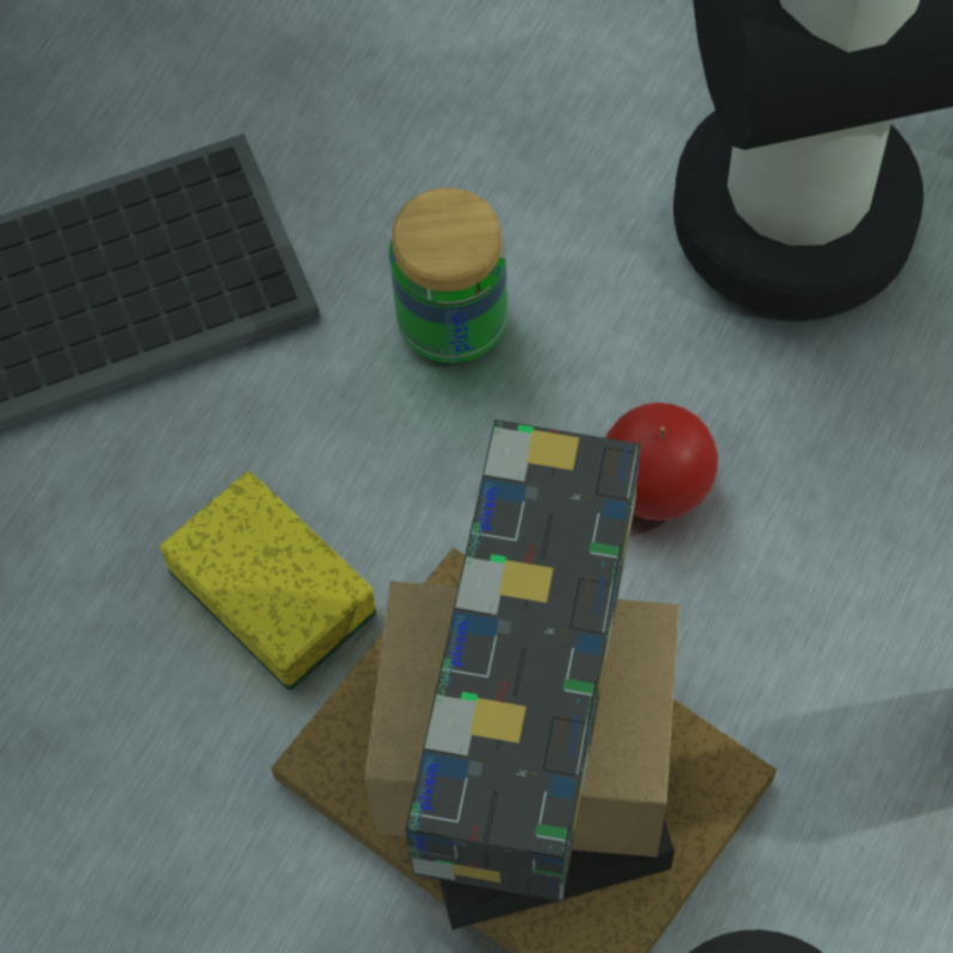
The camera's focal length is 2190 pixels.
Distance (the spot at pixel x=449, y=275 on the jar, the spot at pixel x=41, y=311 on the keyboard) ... 249 millimetres.
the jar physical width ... 61 millimetres.
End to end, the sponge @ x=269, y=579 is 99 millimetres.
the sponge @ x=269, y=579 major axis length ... 99 millimetres.
